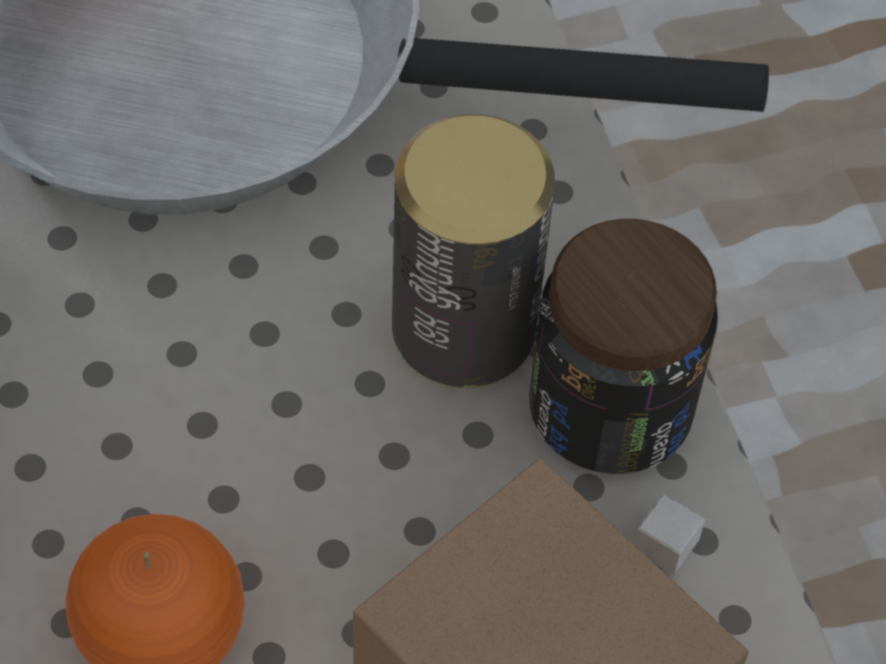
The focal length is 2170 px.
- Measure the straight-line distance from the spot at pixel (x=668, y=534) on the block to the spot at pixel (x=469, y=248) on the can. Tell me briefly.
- Around 0.151 meters.
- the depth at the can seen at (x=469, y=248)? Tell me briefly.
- Around 0.88 meters.
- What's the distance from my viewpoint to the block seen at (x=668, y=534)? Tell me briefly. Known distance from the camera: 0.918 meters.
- The answer is 0.918 meters.
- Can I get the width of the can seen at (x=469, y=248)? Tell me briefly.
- 0.064 meters
